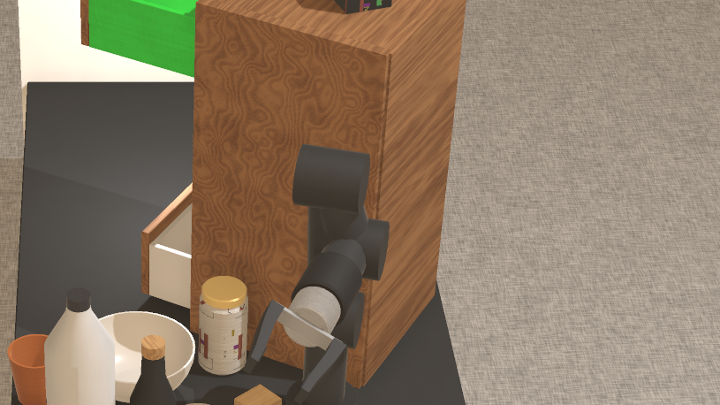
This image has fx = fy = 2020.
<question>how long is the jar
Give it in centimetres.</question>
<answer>Approx. 14 cm.</answer>
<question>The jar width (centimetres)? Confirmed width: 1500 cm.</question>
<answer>I think there's been a mix-up: it looks like 7 cm, not 1500 cm.</answer>
